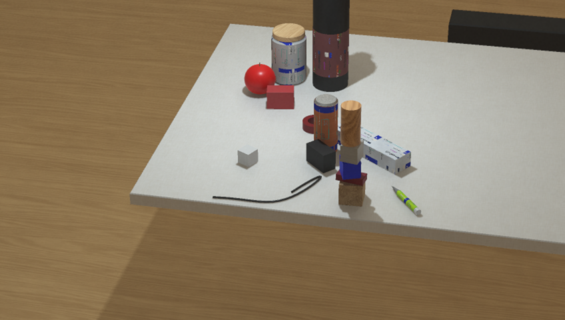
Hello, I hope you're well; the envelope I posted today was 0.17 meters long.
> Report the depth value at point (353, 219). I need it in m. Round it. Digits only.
2.5
